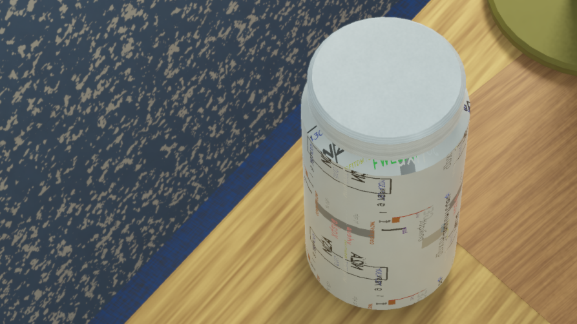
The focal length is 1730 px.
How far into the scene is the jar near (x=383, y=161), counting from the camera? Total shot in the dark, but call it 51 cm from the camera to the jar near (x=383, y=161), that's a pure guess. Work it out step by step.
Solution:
Physical size ≈ 6.6 cm
Edge pixels: (303, 163), (464, 163)
Size in the image = 464 − 303 = 161 px
Distance from the camera = focal length × physical size ÷ size in the image = 1730 × 6.6 ÷ 161 = 70.9 cm
